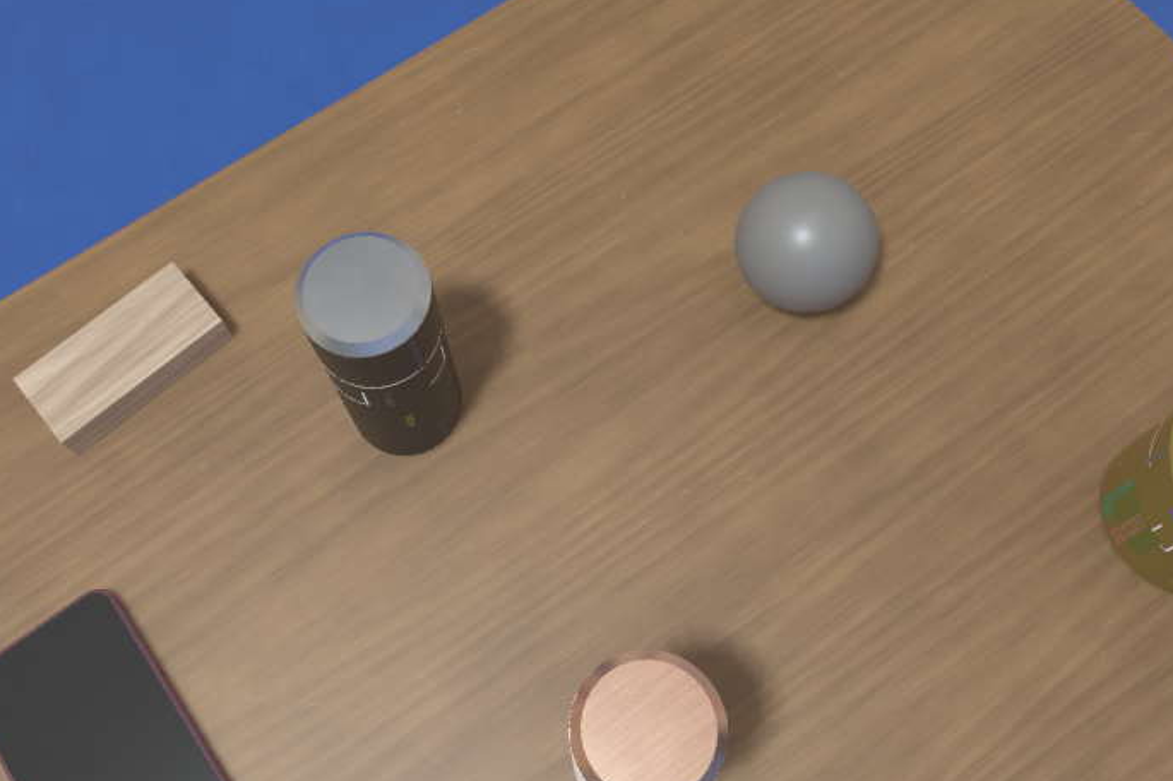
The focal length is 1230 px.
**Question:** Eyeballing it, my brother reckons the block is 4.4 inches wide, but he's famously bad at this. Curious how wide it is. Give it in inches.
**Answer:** 1.9 inches

